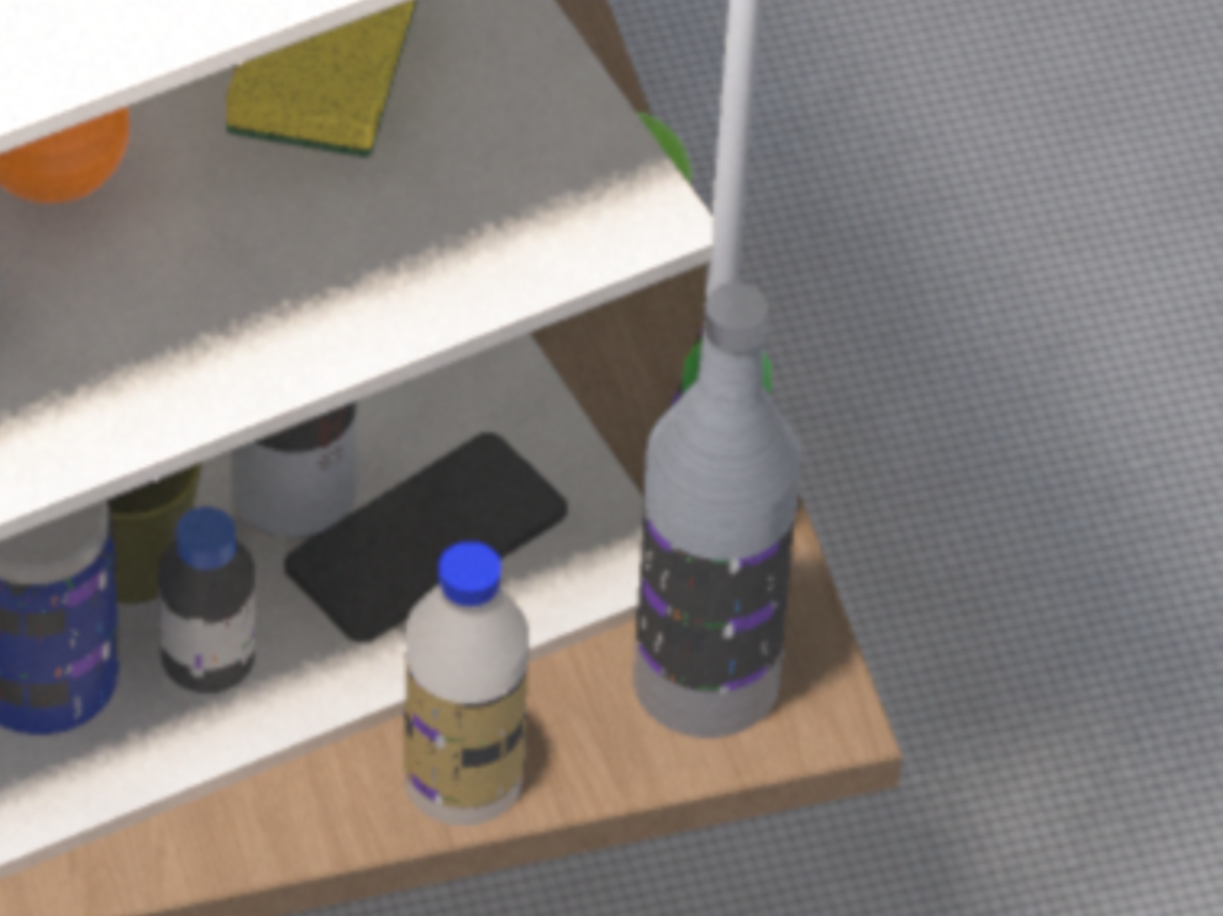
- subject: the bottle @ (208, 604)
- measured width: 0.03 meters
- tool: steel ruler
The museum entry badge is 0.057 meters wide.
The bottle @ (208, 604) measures 0.03 meters across.
